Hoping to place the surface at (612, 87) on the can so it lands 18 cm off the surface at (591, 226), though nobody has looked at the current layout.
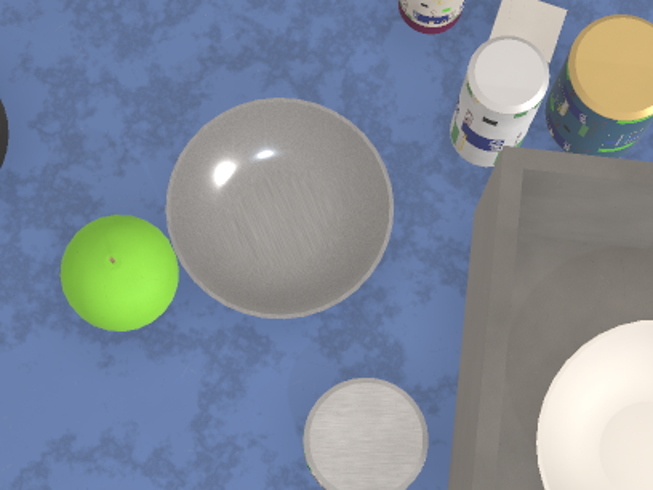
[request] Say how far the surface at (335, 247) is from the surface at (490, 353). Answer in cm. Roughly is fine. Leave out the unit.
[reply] 21
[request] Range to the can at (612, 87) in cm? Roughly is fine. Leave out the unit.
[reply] 102
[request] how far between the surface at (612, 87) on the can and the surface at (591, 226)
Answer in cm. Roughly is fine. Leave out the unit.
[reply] 10
